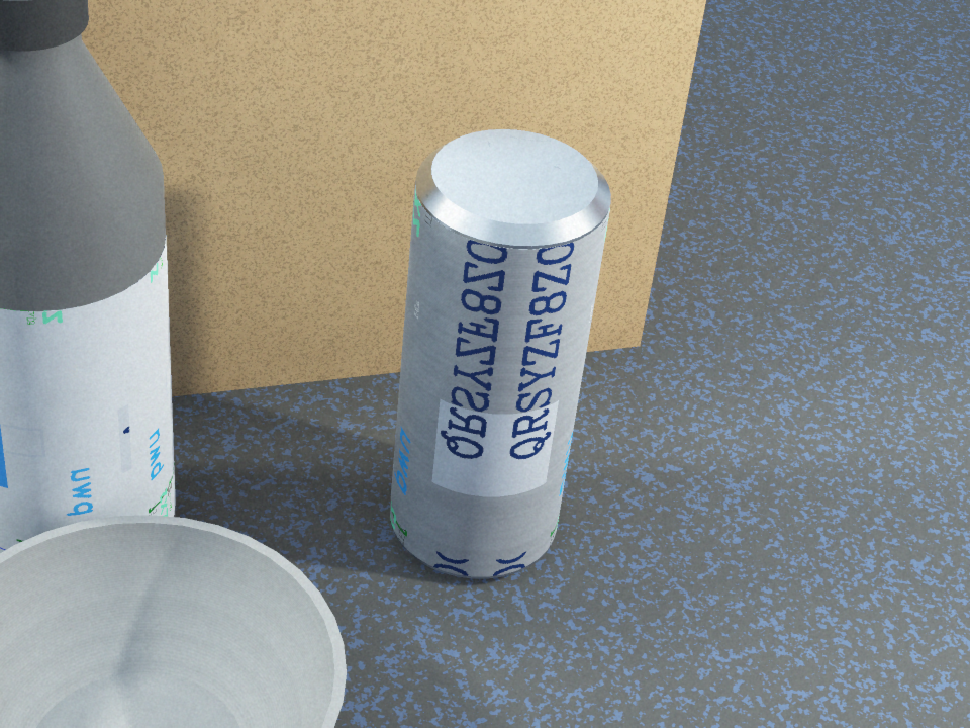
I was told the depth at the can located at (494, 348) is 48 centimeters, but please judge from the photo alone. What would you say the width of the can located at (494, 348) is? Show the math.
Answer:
Depth ≈ 48.8 cm
Endpoints: (403, 341), (583, 367)
Apparent span = √((583 - 403)² + (367 - 341)²) = 182 px
Focal length ≈ 1720 px
Actual span = depth · apparent span / focal length = 48.8 · 182 / 1720 = 5.2 cm
